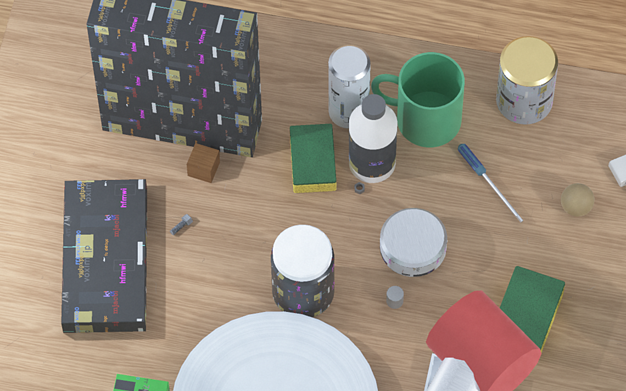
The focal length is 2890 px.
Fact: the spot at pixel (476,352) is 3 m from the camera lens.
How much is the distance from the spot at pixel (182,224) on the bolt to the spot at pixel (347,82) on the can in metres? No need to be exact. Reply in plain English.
A straight line from the spot at pixel (182,224) on the bolt to the spot at pixel (347,82) on the can would be 0.3 m long.
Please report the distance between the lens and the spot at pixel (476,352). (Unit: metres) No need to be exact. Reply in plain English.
The distance from the camera to the spot at pixel (476,352) is 3 m.
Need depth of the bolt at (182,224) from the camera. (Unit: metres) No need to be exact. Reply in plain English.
Measured from the camera, the bolt at (182,224) is 3.7 m away.
